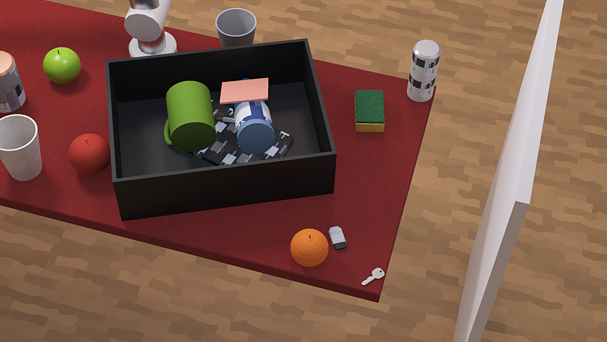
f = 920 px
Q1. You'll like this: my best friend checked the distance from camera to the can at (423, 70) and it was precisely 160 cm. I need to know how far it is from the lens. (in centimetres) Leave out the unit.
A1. 160

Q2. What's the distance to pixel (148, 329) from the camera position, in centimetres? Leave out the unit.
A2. 197

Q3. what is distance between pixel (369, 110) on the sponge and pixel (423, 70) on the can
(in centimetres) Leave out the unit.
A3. 12

